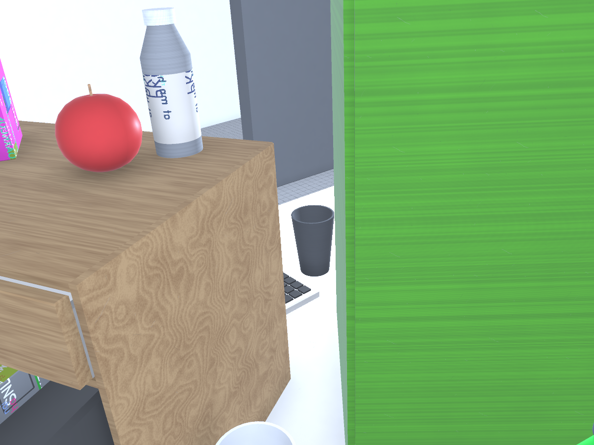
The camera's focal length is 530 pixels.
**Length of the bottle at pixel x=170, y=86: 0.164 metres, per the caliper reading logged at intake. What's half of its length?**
0.082 metres.

